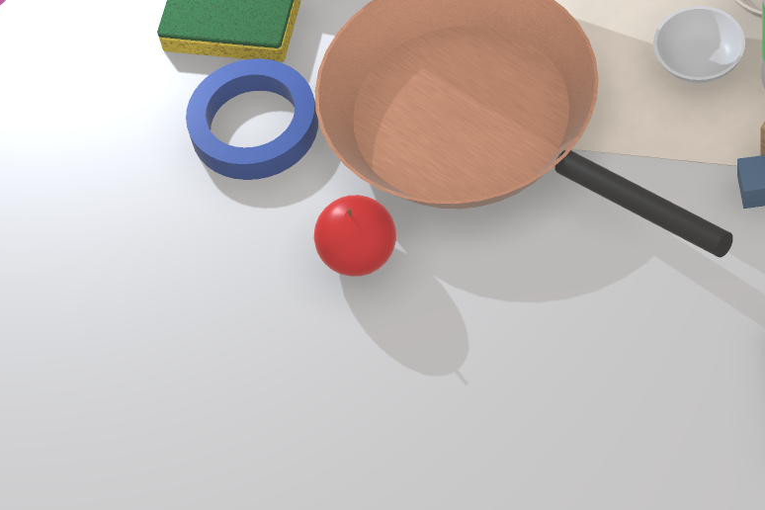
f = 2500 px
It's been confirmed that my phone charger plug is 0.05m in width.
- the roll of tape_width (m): 0.11
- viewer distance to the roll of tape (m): 2.1
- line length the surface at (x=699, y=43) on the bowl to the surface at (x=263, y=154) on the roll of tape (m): 0.39
